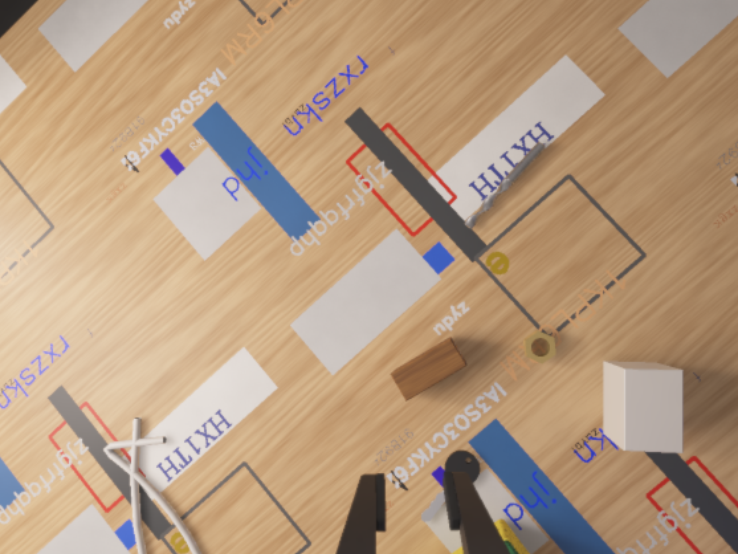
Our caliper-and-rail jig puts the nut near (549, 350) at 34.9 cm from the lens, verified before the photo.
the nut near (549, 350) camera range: 34.9 cm.
